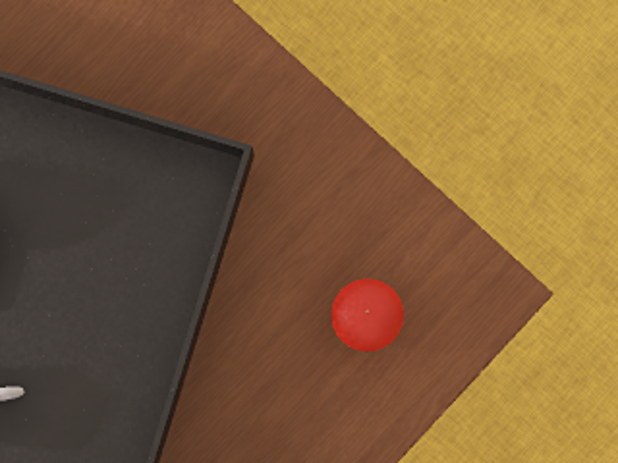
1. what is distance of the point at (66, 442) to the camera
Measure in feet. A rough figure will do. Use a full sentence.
The distance between the lens and the point at (66, 442) is 11 feet.
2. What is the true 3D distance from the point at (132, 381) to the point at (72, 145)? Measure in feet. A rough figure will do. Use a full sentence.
The direct distance between the point at (132, 381) and the point at (72, 145) works out to 1 foot.
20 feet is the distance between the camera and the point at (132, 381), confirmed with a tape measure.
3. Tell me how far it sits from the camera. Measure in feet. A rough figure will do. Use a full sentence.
The z-distance from the camera to the point at (132, 381) is 20 feet.
